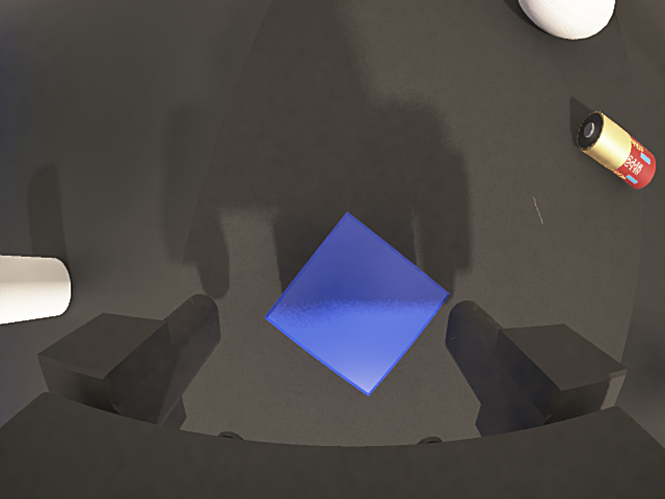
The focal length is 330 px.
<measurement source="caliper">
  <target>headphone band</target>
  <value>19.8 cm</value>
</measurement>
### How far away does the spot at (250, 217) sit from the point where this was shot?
The spot at (250, 217) has a depth from the camera of 15 cm.

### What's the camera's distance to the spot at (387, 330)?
The spot at (387, 330) has a depth from the camera of 10.4 cm.

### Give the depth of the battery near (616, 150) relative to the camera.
The range from the camera to the battery near (616, 150) is 12.8 cm.

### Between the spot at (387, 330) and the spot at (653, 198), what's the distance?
The segment joining the spot at (387, 330) and the spot at (653, 198) has a length of 21.8 cm.

